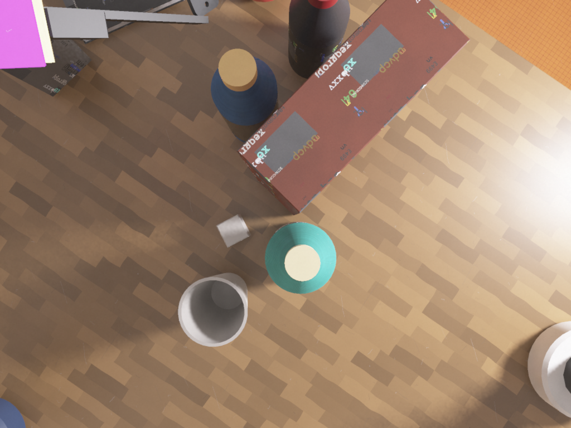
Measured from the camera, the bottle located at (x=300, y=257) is 14 in away.
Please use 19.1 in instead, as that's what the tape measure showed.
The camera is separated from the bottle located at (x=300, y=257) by 19.1 in.
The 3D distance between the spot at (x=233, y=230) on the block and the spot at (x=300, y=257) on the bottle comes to 7.7 in.
